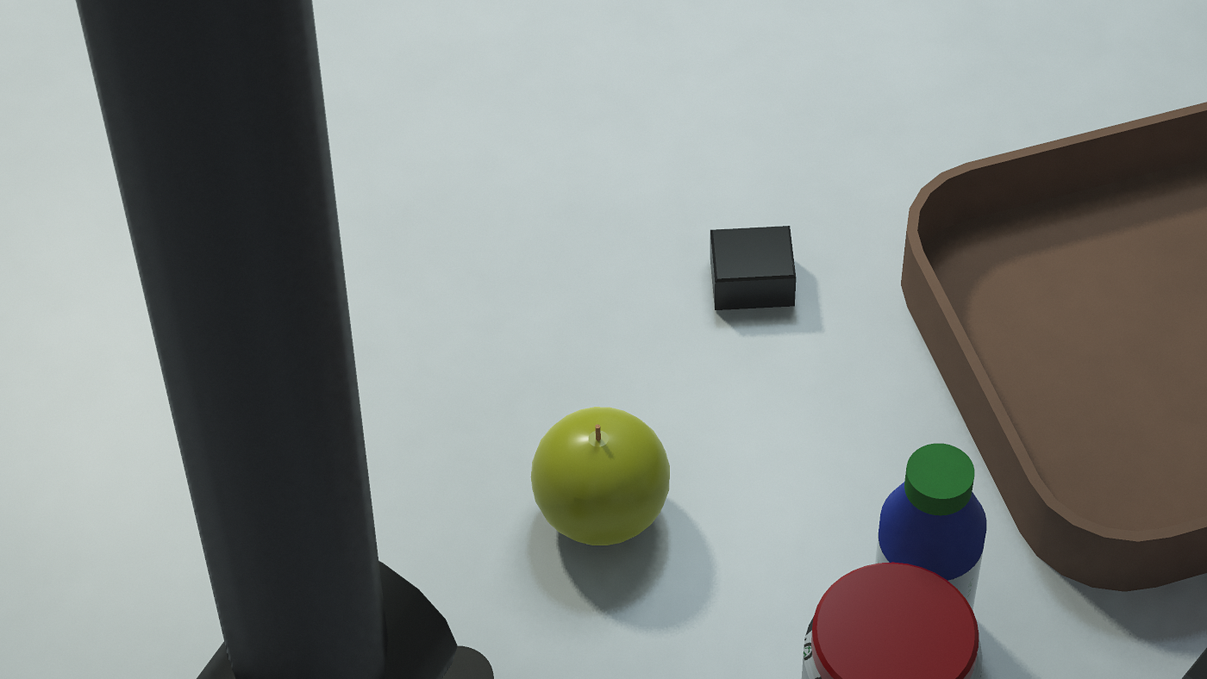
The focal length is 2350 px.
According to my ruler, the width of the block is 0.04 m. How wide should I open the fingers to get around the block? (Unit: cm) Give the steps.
Real size = 4.0 cm (your figure)
Answer: 4.0 cm
